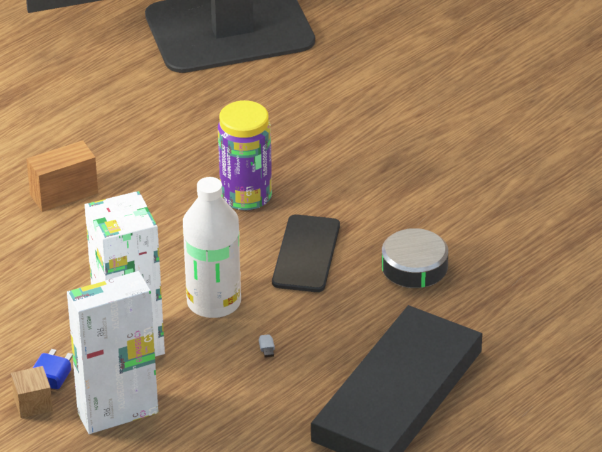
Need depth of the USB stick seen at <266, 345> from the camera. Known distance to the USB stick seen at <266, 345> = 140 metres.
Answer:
I think there's been a mix-up: it looks like 3.19 metres, not 140 metres.
